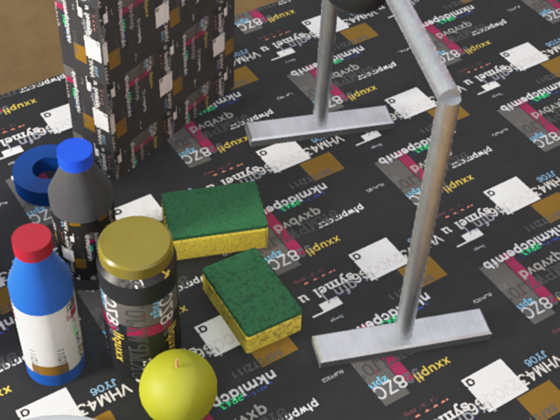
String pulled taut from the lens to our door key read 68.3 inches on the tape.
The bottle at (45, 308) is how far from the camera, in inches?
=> 32.2 inches
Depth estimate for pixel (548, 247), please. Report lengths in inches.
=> 40.5 inches
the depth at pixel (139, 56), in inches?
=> 39.5 inches
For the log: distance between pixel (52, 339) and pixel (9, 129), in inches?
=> 13.8 inches
